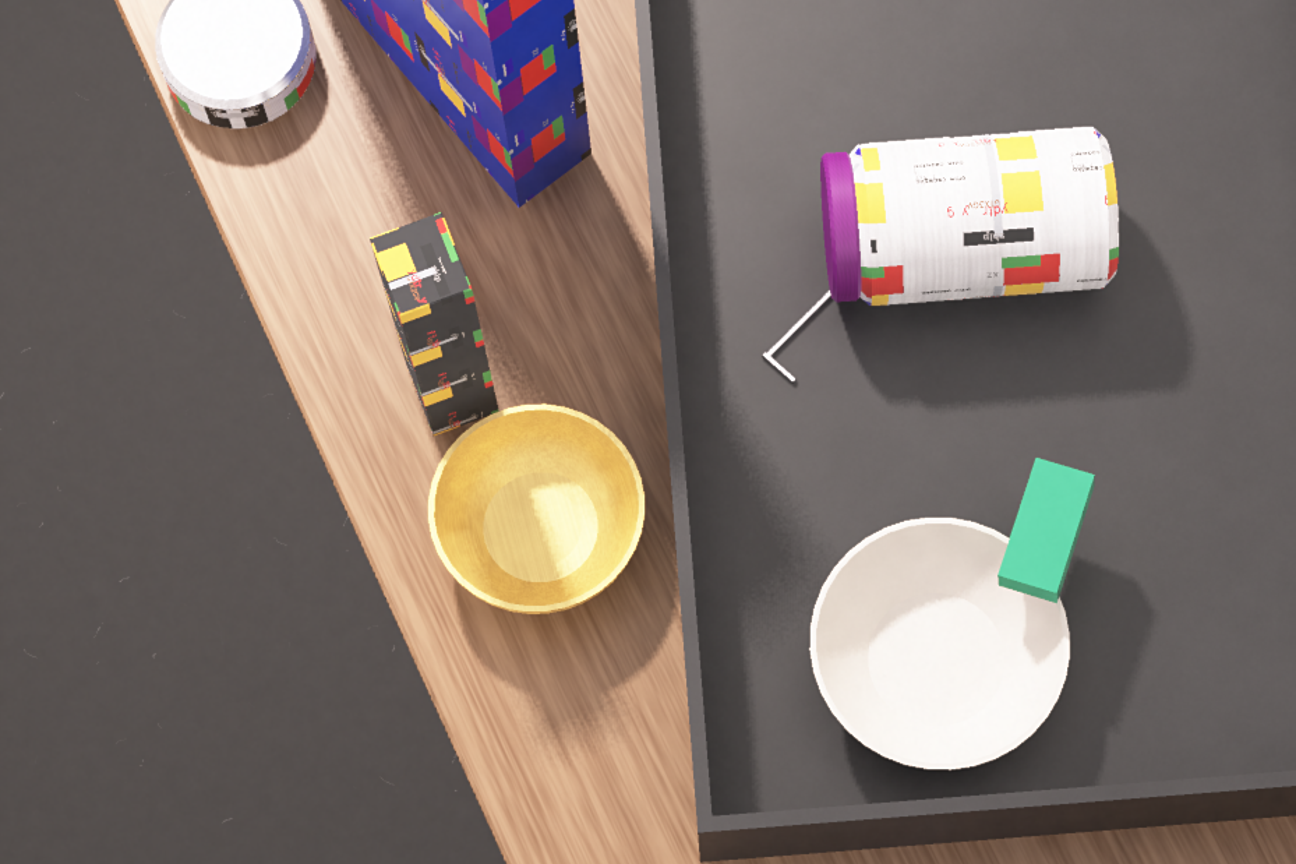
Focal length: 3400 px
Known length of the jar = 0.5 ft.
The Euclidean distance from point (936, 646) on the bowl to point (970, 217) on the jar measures 0.7 ft.
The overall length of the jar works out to 0.5 ft.
